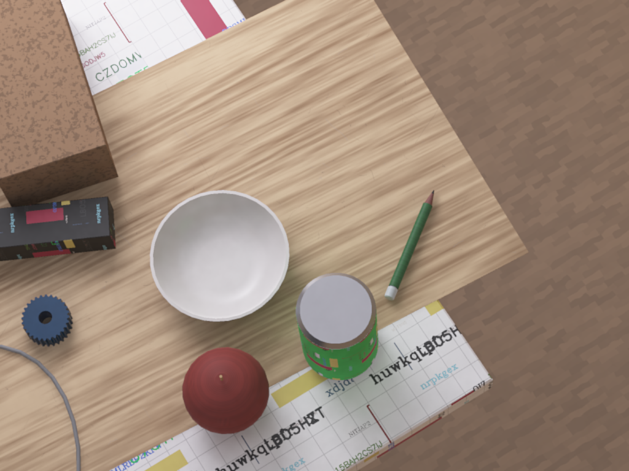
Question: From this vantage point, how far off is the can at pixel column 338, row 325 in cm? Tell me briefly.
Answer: It's 168 cm away.

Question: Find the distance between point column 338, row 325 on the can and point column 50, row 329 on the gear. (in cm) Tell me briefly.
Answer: My estimate is 30 cm.

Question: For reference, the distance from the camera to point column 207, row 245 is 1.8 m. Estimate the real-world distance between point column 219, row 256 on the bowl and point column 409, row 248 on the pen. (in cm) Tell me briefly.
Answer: I get 18 cm.

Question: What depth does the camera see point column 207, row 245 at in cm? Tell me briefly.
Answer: 180 cm from the camera.

